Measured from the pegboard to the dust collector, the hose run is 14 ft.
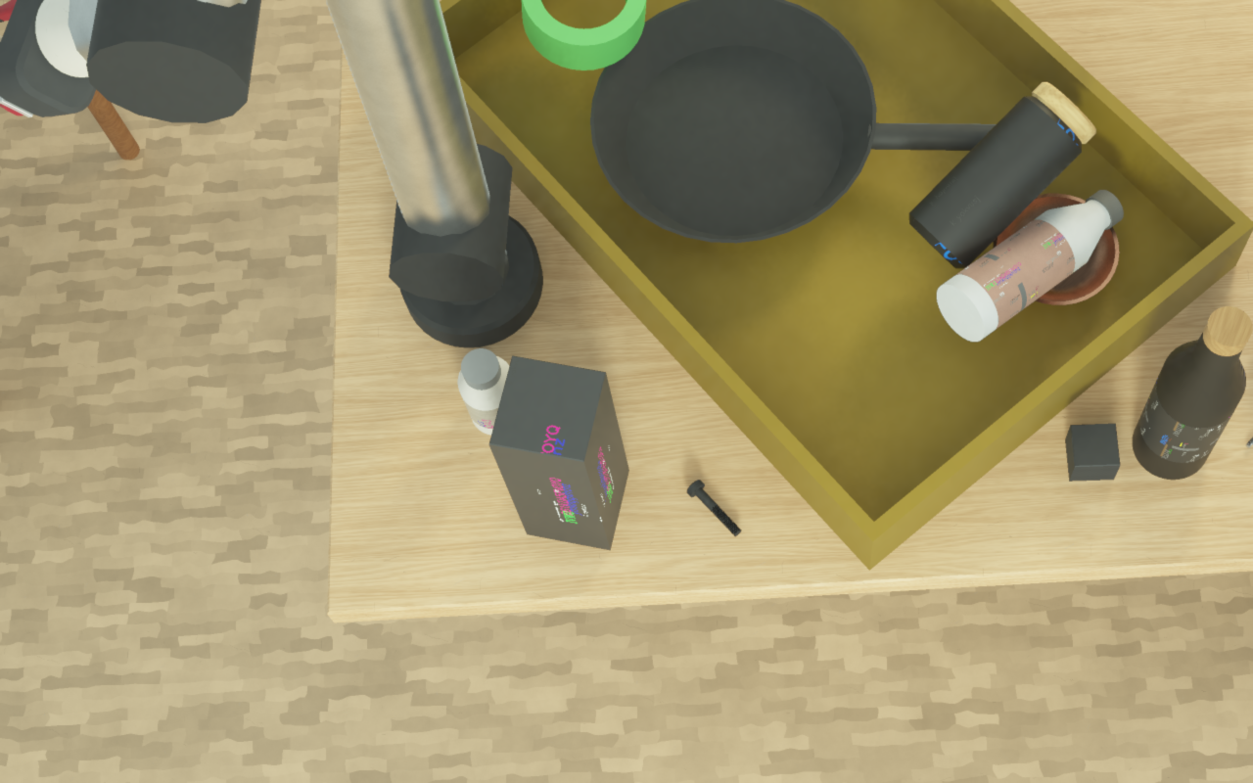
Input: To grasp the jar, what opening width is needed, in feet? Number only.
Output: 0.2
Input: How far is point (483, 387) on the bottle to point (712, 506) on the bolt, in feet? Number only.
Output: 0.7
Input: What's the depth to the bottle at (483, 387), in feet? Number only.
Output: 5
